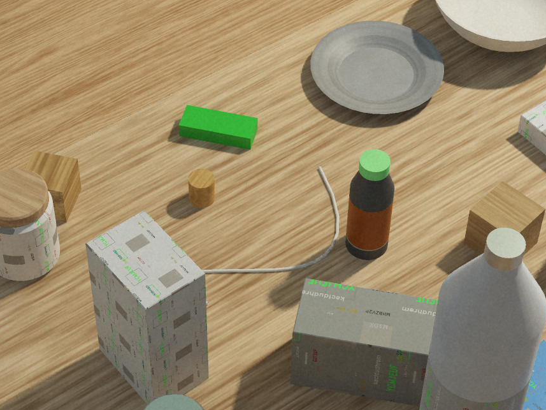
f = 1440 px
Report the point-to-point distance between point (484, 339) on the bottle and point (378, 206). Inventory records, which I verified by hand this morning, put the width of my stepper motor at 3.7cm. 31.4cm
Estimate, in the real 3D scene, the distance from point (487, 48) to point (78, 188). 49.8cm
